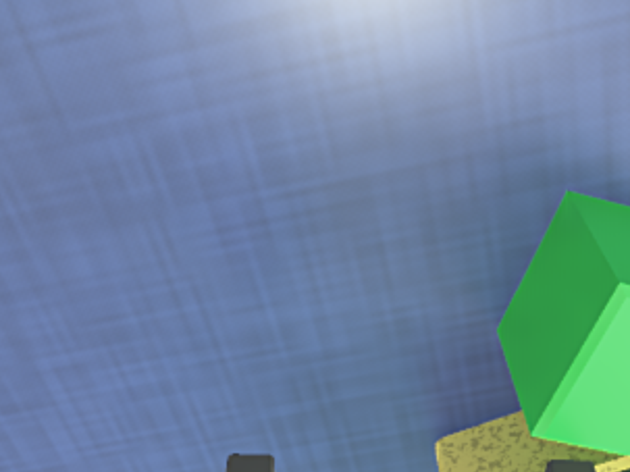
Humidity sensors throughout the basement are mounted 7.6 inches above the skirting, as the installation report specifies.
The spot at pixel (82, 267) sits 6 inches from the camera.
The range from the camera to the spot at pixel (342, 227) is 5.9 inches.
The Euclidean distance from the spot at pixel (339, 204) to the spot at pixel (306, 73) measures 1 inch.
